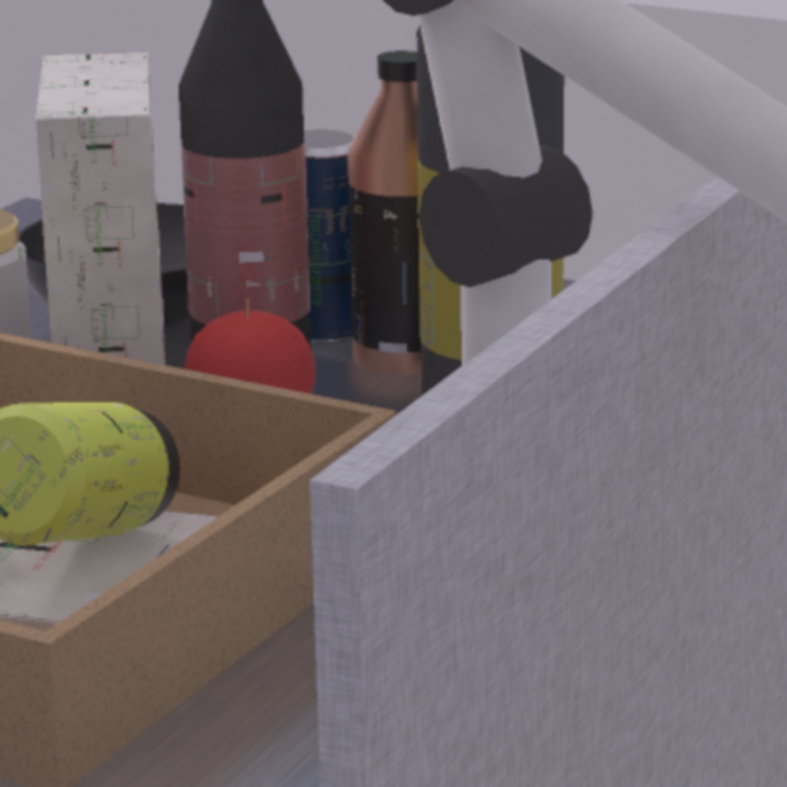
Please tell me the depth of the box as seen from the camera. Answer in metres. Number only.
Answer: 1.42
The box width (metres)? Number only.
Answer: 0.06
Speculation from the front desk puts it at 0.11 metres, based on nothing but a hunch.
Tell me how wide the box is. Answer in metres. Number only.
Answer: 0.06
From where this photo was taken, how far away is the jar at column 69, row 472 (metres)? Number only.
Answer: 1.24
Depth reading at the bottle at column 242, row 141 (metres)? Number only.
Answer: 1.52
